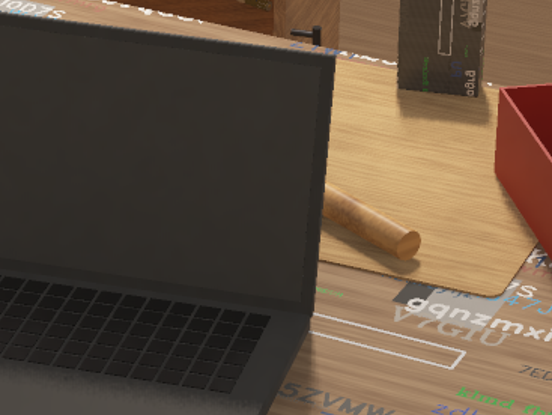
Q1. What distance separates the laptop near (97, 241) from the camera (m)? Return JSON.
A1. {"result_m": 2.02}

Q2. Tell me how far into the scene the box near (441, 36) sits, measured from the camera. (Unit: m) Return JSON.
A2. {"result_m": 2.33}

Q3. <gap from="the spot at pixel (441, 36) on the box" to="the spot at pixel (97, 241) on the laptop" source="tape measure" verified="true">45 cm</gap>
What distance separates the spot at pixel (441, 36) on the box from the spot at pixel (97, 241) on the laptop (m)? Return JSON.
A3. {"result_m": 0.45}

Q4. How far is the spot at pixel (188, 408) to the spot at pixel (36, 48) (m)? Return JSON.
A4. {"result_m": 0.31}

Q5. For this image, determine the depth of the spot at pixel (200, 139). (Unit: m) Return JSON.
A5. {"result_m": 1.98}

